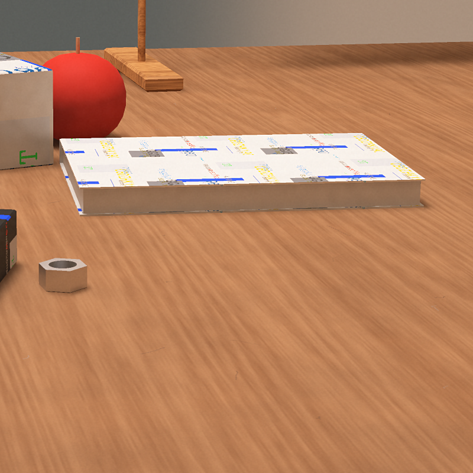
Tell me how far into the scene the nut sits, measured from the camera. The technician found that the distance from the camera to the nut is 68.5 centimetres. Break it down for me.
Depth ≈ 68.5 cm (given)
There's nothing to calculate: the depth is 68.5 cm.
